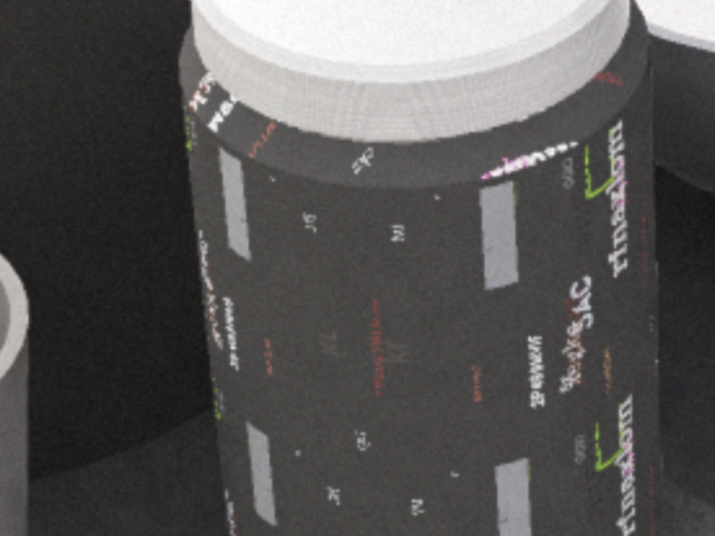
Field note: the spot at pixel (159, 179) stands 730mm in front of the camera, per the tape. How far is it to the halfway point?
365mm
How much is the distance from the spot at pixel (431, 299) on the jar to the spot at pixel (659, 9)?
223mm
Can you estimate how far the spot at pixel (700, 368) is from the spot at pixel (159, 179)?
103mm
